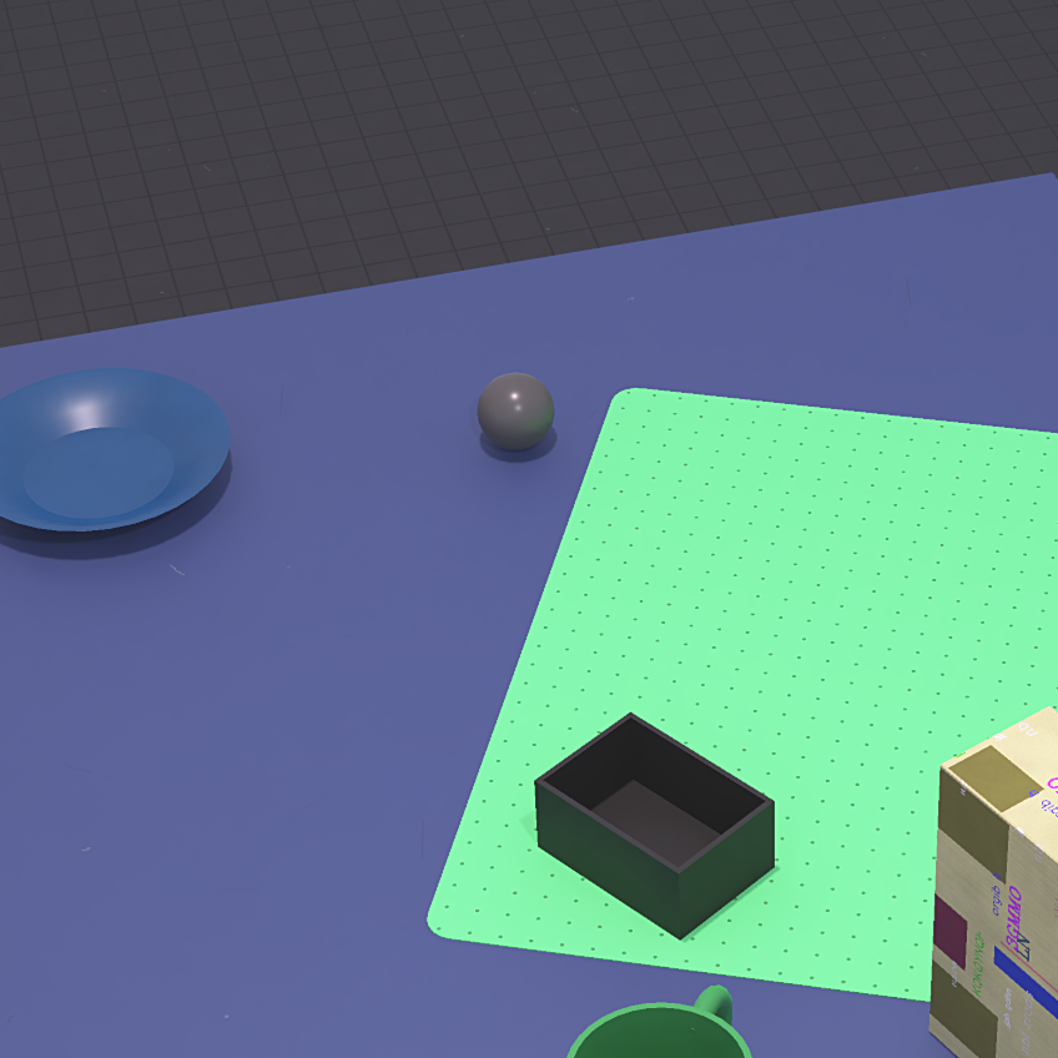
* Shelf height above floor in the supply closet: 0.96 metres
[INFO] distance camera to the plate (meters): 1.98
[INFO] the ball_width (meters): 0.04
